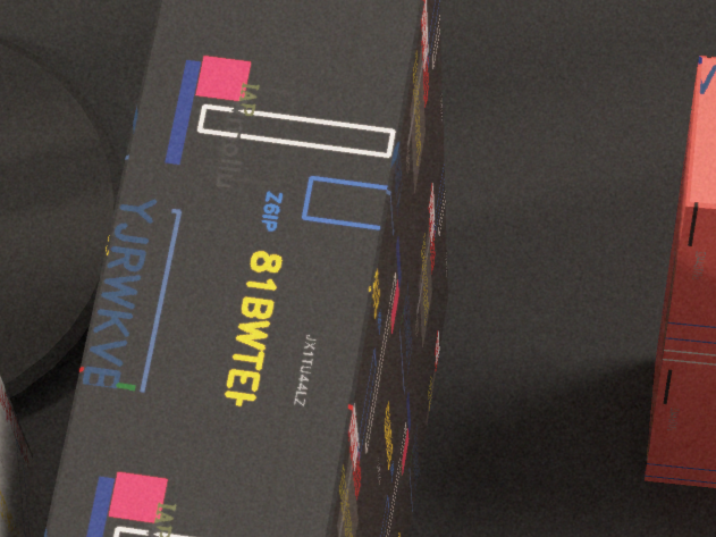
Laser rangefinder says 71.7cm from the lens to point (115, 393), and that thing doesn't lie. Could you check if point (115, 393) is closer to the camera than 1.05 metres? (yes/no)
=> yes
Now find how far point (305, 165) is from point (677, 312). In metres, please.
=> 0.143 metres
